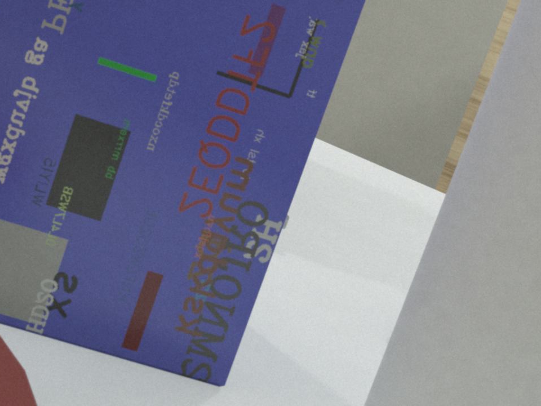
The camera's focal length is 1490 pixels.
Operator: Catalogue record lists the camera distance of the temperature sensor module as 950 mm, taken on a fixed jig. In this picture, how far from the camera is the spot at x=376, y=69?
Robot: 3343 mm.
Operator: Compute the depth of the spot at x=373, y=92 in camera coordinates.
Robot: 3349 mm.
